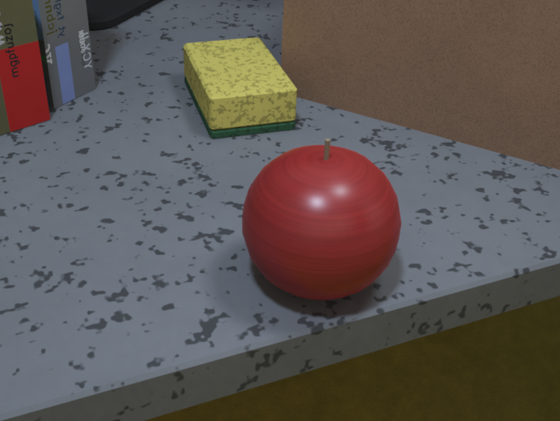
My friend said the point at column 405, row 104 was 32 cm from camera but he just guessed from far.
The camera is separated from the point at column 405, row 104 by 52 cm.
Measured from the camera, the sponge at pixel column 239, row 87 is 49.8 cm away.
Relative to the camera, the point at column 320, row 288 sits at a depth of 34.5 cm.
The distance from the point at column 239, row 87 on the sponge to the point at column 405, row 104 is 11.7 cm.
